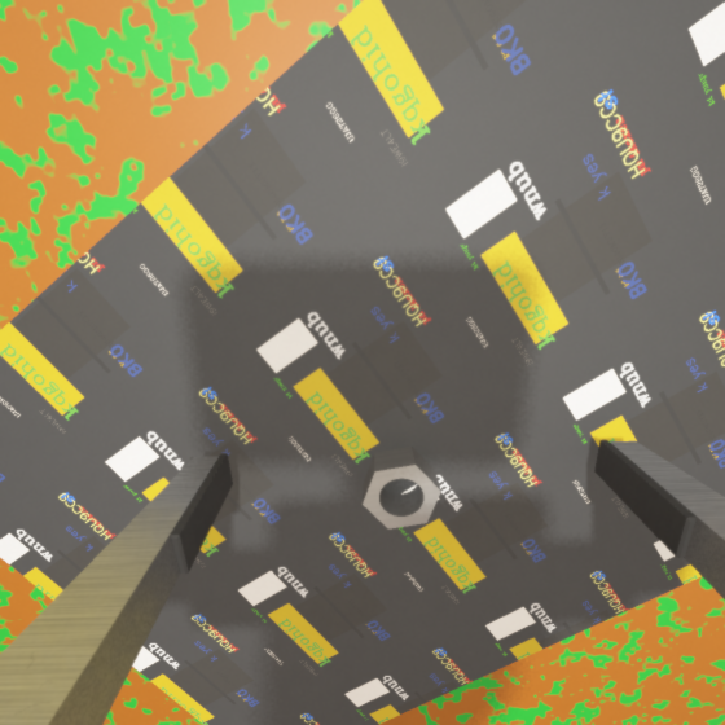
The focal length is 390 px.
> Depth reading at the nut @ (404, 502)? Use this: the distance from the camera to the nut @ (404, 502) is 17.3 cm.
I'll go with the given 17.3 cm.
